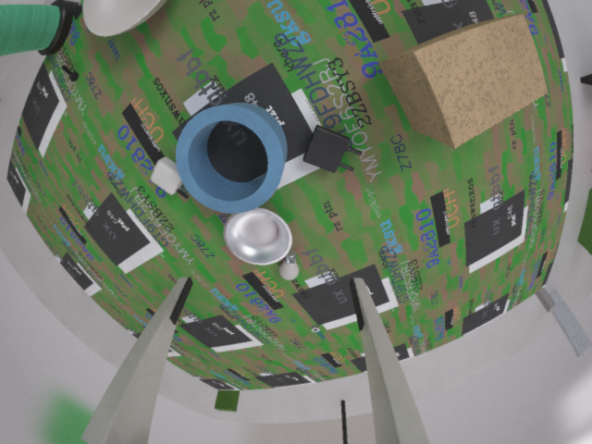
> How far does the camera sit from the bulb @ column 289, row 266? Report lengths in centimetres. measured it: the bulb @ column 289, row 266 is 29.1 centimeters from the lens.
29.1 centimeters
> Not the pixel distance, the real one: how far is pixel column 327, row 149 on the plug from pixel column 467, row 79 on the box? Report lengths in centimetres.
14.4 centimeters
